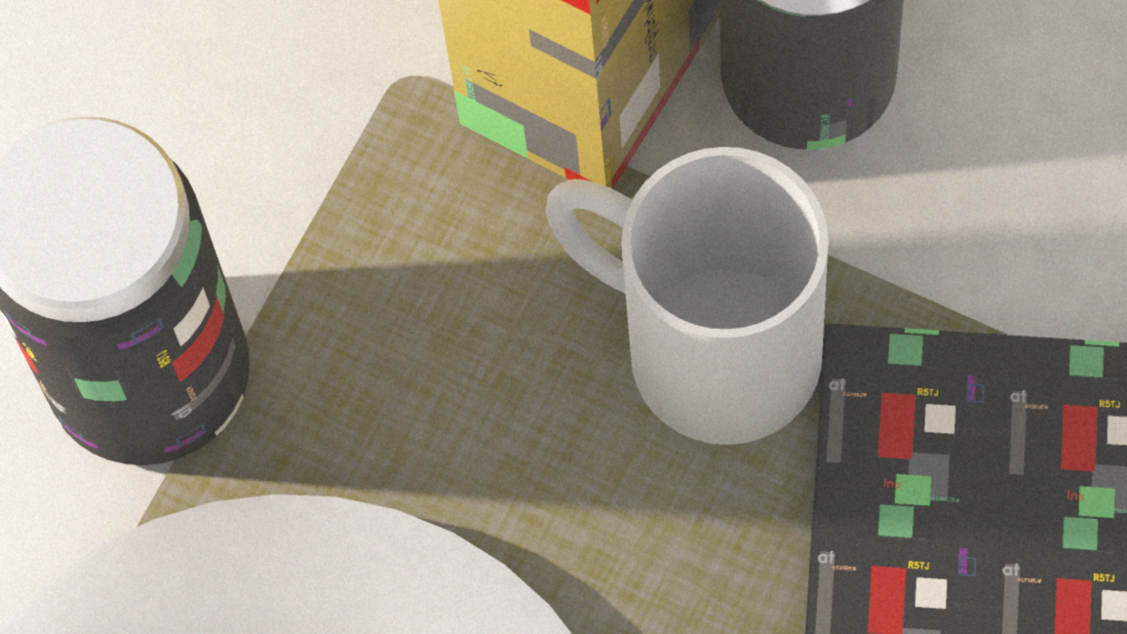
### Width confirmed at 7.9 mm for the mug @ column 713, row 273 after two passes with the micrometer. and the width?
About 7.9 cm, going by the photo. Is 7.9 mm a typo?

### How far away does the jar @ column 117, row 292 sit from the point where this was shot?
Roughly 116.8 cm from the viewpoint.

